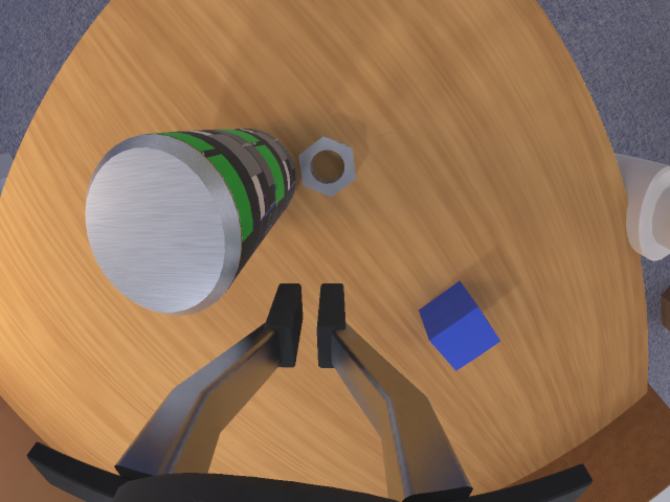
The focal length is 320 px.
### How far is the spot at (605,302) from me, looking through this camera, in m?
Close to 0.234 metres.

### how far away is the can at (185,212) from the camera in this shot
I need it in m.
I'd say 0.091 metres.

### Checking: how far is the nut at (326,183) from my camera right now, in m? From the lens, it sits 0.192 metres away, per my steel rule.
I'll go with the given 0.192 metres.

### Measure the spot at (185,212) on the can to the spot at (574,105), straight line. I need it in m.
I get 0.256 metres.

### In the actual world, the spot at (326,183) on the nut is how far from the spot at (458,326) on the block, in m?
It comes to 0.125 metres.

